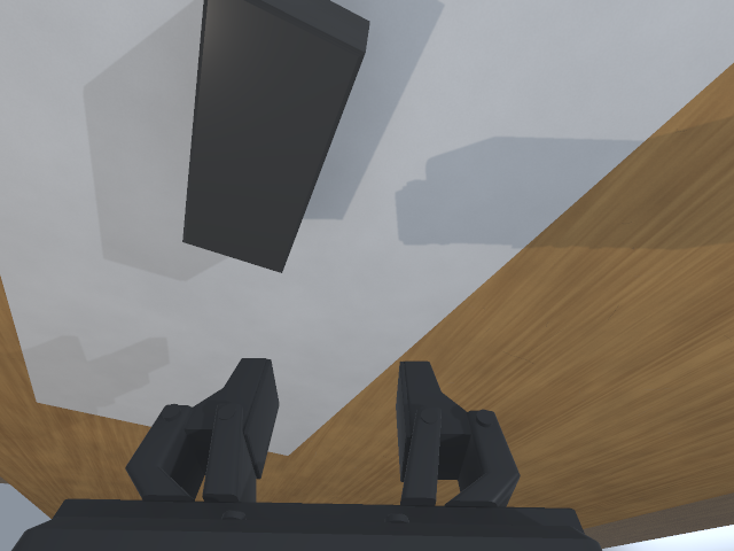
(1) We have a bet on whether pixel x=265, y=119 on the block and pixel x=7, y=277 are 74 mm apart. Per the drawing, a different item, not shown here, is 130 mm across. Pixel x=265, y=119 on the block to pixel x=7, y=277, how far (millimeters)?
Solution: 230 mm.
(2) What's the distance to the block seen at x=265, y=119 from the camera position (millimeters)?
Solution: 110 mm.
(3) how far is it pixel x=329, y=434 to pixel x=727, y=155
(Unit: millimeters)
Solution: 373 mm.
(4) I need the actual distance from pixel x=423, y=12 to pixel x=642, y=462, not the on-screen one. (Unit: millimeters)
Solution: 504 mm.
